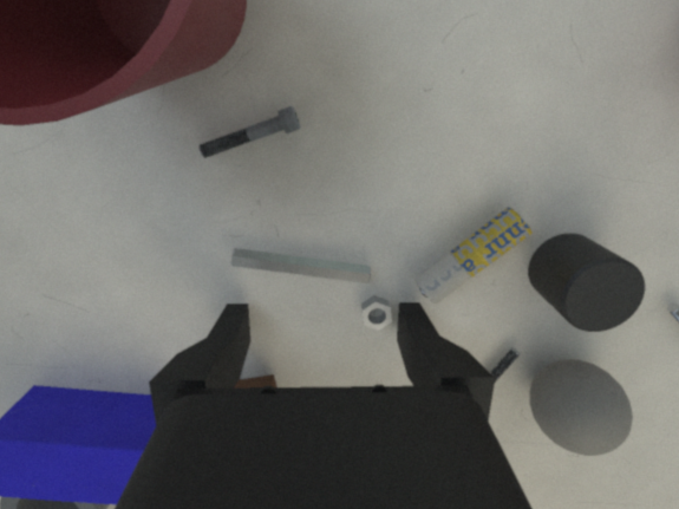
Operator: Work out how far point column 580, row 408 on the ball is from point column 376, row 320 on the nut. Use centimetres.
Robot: 9
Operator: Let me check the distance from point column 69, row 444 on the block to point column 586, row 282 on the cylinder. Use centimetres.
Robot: 21.9
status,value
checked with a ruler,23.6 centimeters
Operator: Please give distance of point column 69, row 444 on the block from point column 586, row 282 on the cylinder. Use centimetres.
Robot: 23.6
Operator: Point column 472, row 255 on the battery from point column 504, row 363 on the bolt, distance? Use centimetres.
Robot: 6.9
